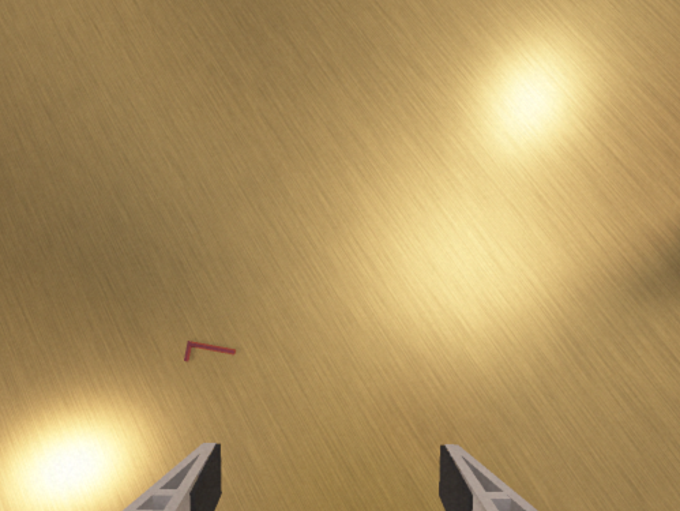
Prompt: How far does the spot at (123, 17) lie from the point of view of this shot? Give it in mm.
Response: 522 millimeters

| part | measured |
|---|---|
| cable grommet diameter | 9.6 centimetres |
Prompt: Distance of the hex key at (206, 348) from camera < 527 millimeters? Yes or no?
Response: yes

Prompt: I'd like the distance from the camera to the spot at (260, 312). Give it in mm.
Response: 418 millimeters

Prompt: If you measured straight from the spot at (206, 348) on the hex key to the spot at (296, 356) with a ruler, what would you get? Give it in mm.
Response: 88 millimeters

